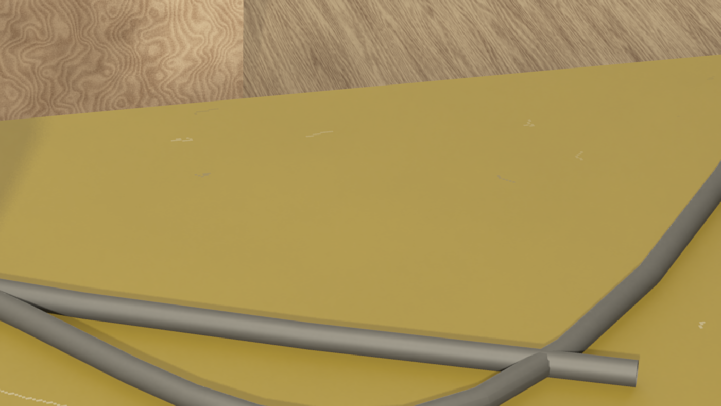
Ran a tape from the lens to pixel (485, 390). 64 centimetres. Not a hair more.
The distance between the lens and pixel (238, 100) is 78 centimetres.
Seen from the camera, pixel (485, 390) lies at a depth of 64 centimetres.
